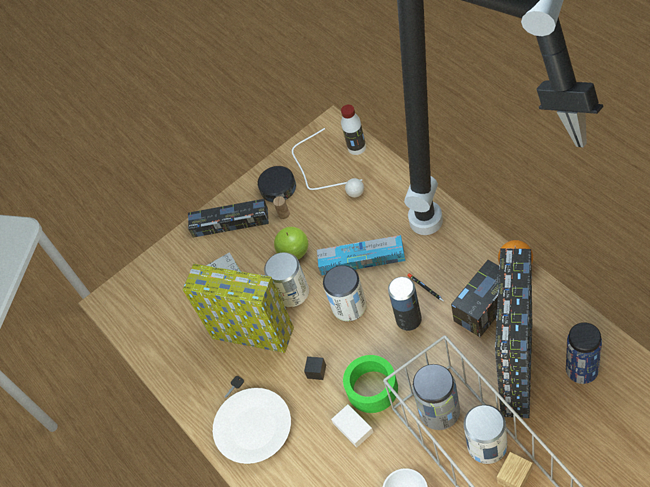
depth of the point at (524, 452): 1.79 m
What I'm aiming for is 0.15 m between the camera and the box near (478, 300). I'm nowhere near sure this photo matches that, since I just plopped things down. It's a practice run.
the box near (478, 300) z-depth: 1.89 m
